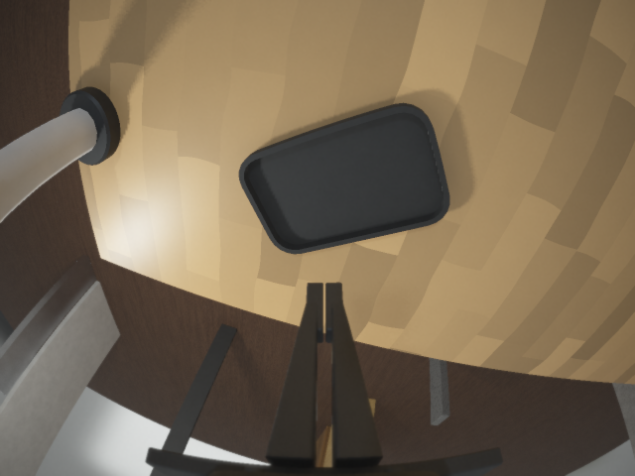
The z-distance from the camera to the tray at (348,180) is 0.284 m.
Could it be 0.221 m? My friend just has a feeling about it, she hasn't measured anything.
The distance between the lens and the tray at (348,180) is 0.284 m.
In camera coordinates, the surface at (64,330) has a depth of 1.566 m.
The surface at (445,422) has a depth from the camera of 2.111 m.
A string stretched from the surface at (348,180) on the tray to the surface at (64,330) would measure 2.153 m.
